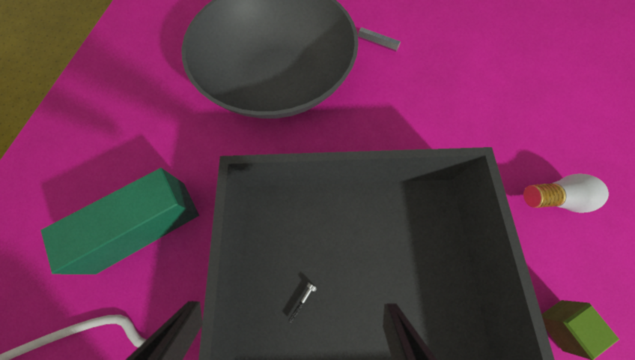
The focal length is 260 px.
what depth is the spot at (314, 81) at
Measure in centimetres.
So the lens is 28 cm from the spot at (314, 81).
28 cm
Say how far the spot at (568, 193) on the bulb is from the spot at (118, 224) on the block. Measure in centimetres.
35.1 cm
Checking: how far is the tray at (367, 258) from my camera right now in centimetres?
21.8 cm
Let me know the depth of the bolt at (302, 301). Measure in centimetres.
20.2 cm
